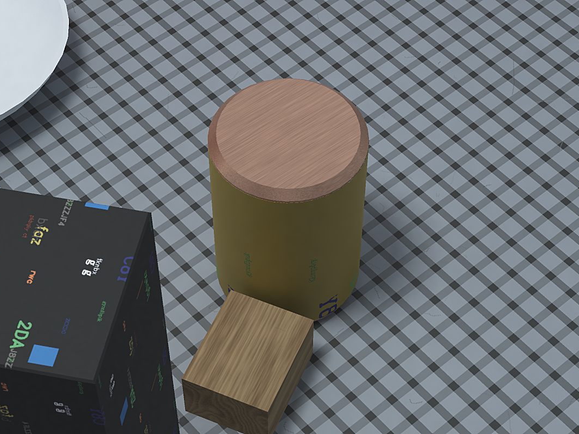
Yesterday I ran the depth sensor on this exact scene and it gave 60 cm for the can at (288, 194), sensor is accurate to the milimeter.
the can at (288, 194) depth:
60 cm
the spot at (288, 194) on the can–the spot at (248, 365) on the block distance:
9 cm
